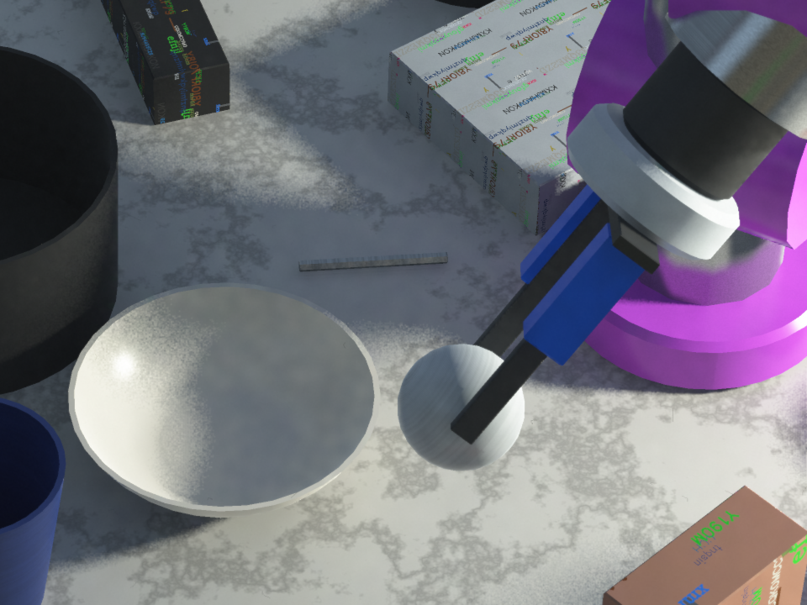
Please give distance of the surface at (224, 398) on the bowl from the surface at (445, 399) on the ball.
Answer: about 0.32 metres
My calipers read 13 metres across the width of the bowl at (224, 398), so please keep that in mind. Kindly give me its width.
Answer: Roughly 0.15 metres. The 13 metres figure must have the wrong number or unit.
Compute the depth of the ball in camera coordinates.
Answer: about 1.56 metres
